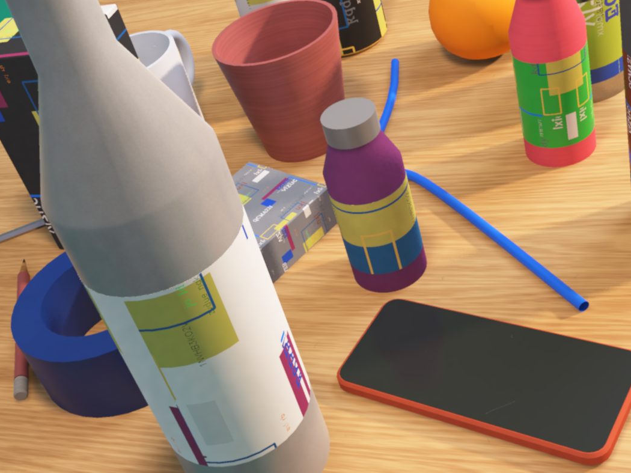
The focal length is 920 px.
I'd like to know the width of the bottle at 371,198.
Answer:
Roughly 0.043 m.
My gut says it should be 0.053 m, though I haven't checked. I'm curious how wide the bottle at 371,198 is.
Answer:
I'd put it at 0.043 m.
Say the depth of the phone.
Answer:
I'd say 0.458 m.
